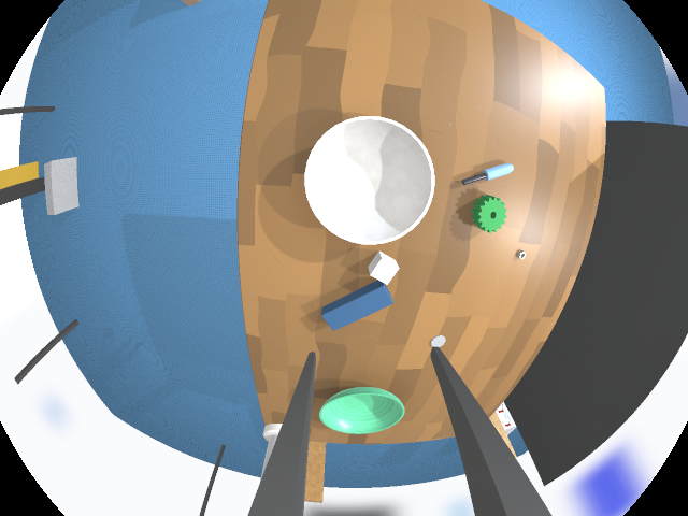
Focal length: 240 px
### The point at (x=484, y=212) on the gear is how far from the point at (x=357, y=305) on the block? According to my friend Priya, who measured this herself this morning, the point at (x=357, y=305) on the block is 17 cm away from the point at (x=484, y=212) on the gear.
17 cm

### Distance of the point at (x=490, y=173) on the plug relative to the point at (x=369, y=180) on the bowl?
Approximately 13 cm

